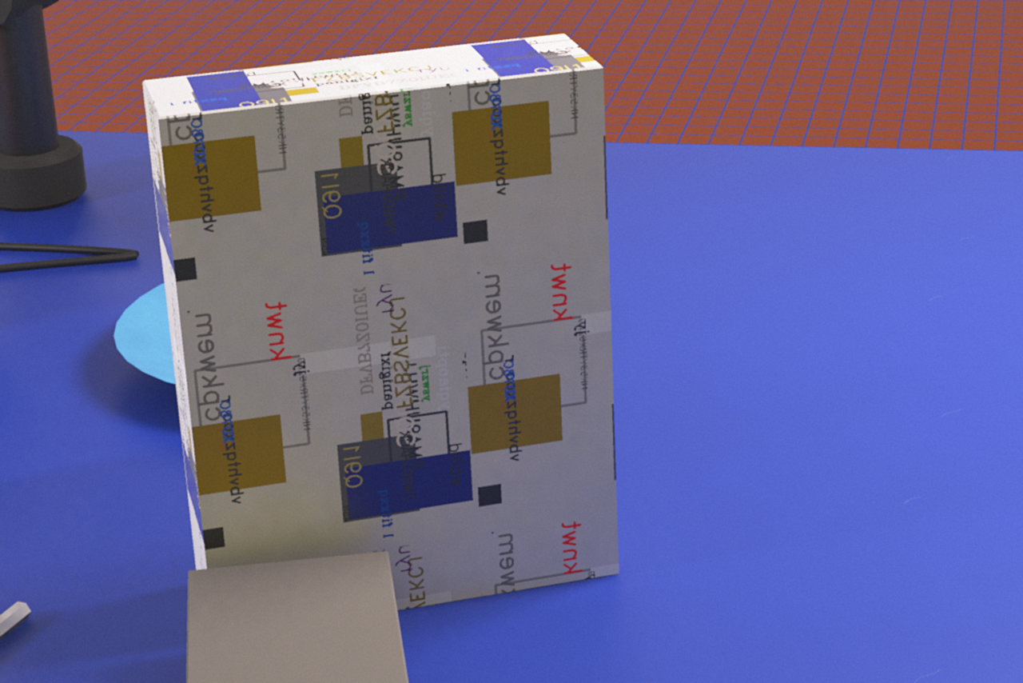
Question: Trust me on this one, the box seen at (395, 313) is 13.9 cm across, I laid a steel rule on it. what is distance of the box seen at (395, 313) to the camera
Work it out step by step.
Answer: Physical size = 13.9 cm (your figure)
Opposite edges: (172, 356), (610, 307)
Apparent size = √((610 − 172)² + (356 − 307)²) = 441 px
Focal length ≈ 2290 px
Distance from the camera = focal length × physical size / apparent size = 2290 × 13.9 / 441 = 72.2 cm
